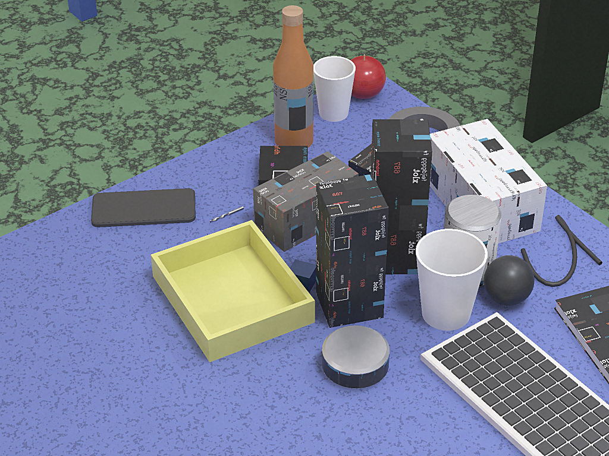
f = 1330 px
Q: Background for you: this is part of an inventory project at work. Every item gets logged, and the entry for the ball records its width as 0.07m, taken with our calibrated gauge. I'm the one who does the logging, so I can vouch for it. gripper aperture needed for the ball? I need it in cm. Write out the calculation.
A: Actual size ≈ 7.0 cm (from the question)
So the width is 7.0 cm.
